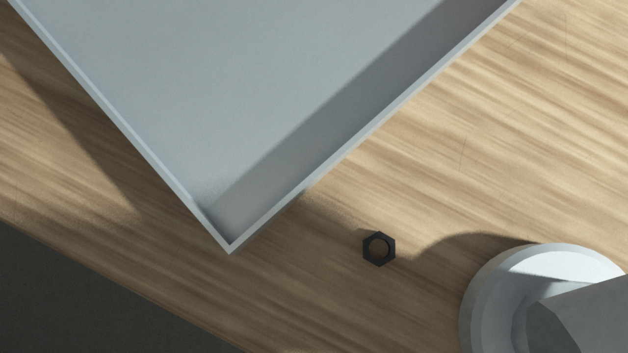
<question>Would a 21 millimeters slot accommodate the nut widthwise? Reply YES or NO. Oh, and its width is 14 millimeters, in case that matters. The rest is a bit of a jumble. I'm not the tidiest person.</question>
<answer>YES</answer>
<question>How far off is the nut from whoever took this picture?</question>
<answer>The camera is 300 millimeters from the nut.</answer>
